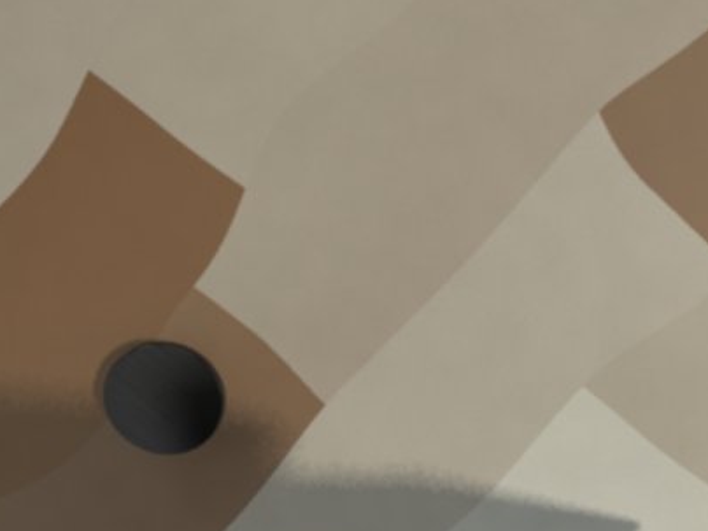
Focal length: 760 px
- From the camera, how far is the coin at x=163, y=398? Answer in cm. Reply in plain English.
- Roughly 13.2 cm from the viewpoint.
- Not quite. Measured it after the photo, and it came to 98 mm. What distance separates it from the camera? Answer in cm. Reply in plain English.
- It's 9.8 cm away.
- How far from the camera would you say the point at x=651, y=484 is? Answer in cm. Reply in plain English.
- That's 9.7 cm.
